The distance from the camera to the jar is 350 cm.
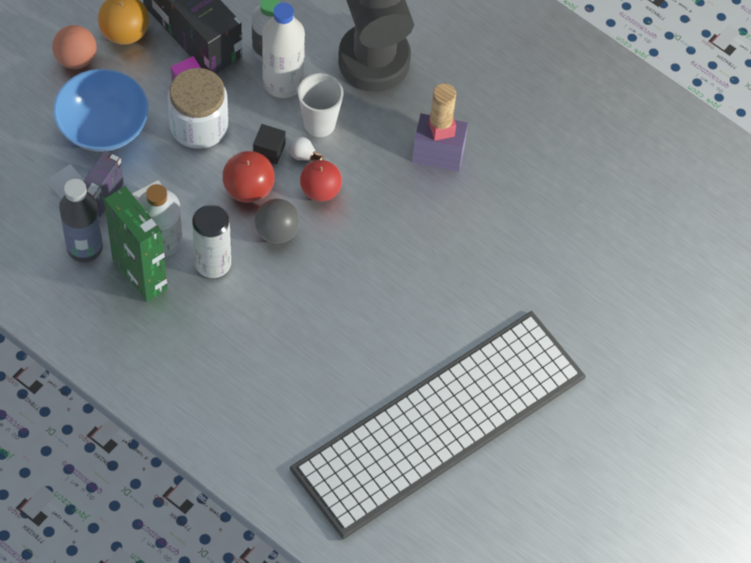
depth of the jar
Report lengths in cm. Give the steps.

Depth = 350.0 cm (as stated)
Answer: 350.0 cm
